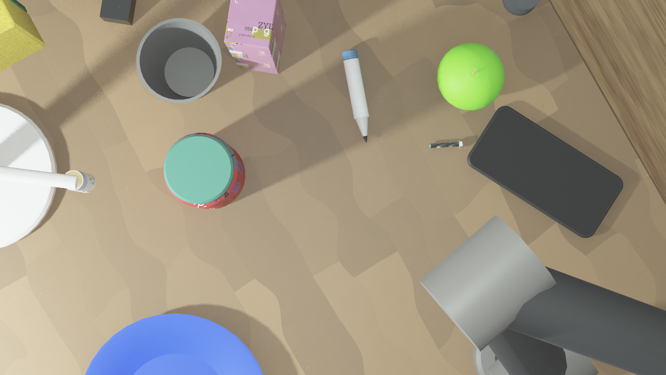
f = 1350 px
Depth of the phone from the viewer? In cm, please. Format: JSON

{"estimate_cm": 129}

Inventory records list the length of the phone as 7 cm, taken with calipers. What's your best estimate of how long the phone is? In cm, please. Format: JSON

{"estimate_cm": 7}

